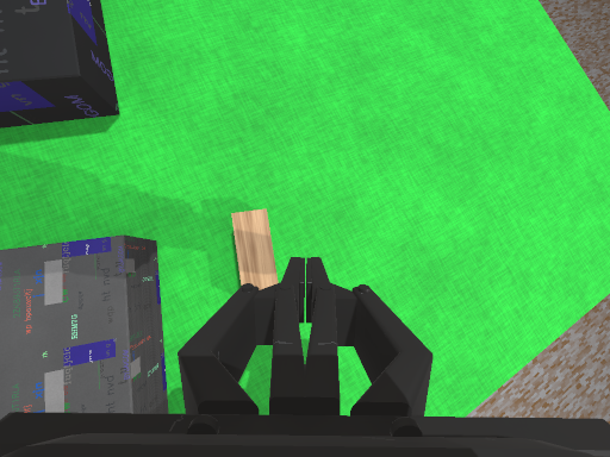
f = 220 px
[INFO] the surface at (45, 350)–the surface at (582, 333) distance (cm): 226
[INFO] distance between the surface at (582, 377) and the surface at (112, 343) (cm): 224
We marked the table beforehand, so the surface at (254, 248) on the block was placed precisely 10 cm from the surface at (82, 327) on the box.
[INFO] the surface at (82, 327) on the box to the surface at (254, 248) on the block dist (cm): 10
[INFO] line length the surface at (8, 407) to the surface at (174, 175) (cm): 15
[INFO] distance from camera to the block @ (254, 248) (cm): 15
